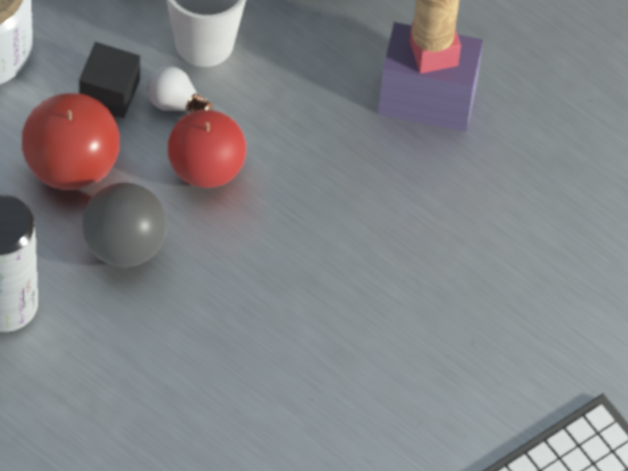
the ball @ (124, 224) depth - 320 centimetres.
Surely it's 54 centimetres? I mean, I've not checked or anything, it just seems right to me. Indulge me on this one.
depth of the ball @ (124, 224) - 320 centimetres.
